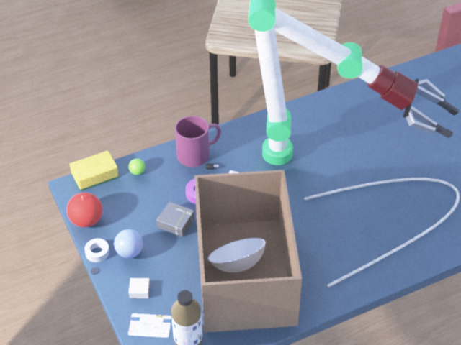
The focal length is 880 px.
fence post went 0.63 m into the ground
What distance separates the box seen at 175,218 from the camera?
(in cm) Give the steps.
Actual size: about 7.4 cm
Edge pixels: (160, 213), (189, 224)
Size in the image = sqrt((189 - 160)^2 + (224 - 213)^2) = 31 px
Distance = focal length * actual size / size in the image = 880 * 7.4 / 31 = 210.1 cm
